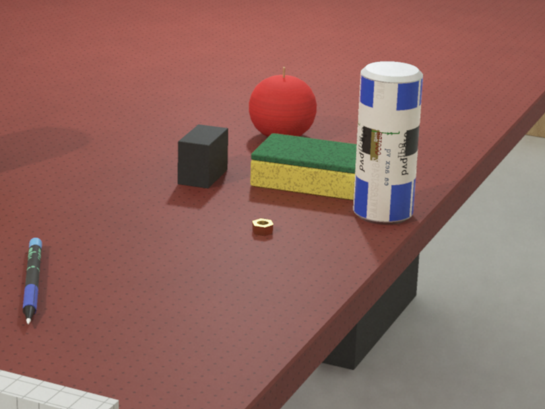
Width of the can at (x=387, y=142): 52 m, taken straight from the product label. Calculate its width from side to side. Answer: I think there's been a mix-up: it looks like 52 millimeters, not 52 m.
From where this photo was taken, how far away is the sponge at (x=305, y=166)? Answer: 1256 millimeters
